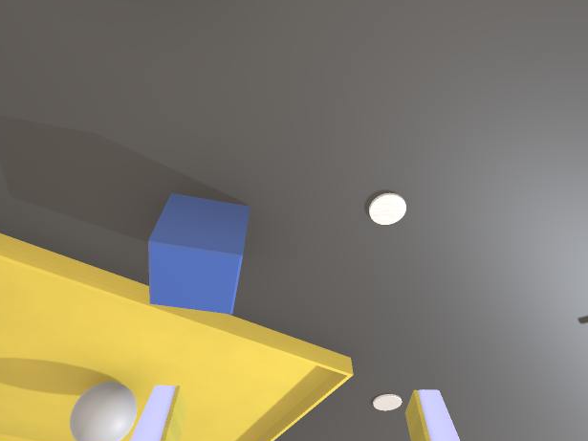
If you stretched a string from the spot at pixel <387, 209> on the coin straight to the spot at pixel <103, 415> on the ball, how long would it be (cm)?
Roughly 23 cm in a straight line.
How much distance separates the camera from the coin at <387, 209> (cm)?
Looks like 18.9 cm.
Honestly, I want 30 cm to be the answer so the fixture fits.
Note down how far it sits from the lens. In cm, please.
Close to 18.9 cm.
